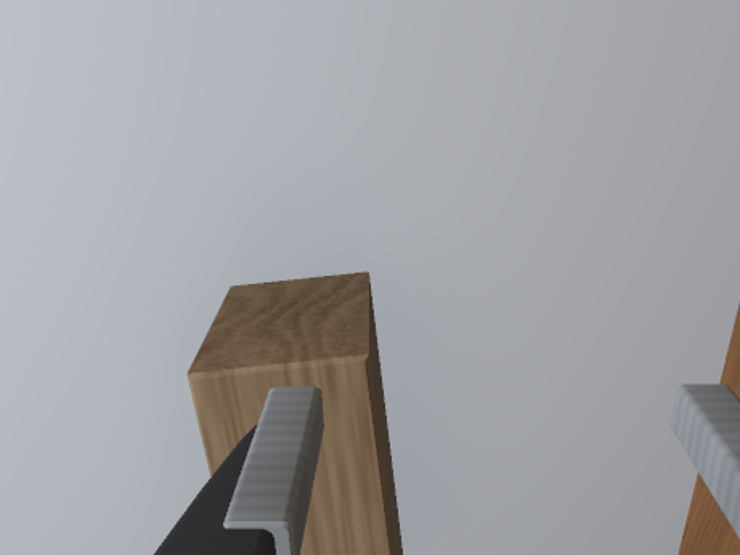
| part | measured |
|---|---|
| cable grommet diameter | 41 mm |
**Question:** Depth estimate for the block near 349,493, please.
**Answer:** 138 mm

